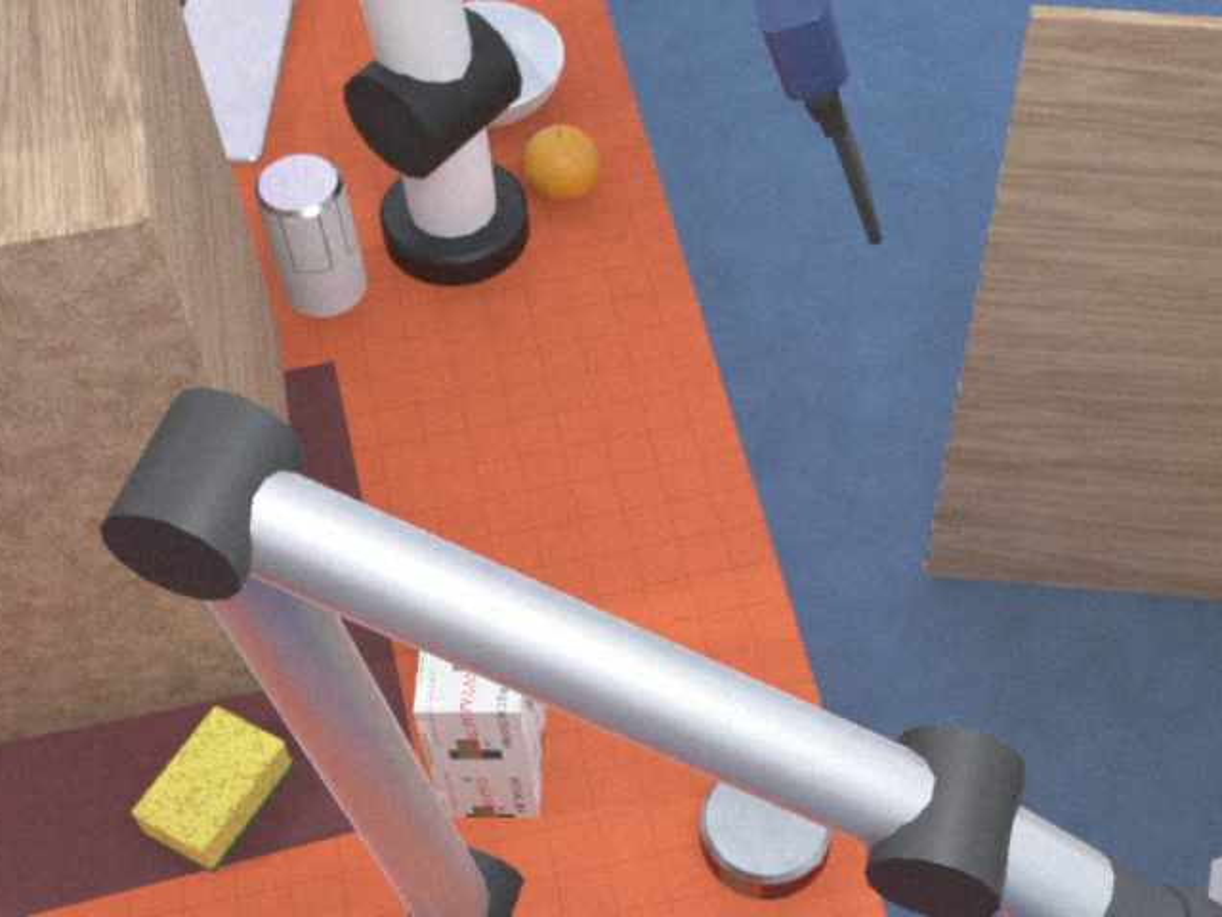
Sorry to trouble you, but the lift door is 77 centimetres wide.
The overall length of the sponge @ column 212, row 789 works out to 9 centimetres.
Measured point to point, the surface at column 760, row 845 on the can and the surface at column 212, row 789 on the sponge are 35 centimetres apart.
